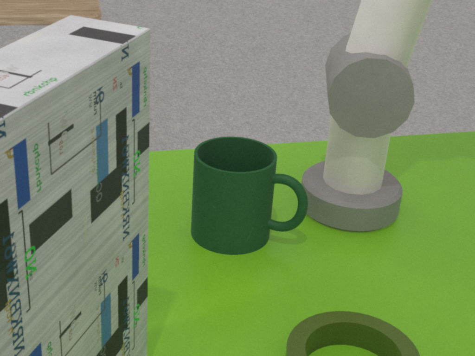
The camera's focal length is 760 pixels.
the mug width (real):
11.1cm.
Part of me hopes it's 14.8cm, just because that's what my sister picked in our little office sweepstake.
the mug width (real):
11.1cm.
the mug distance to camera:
71.5cm.
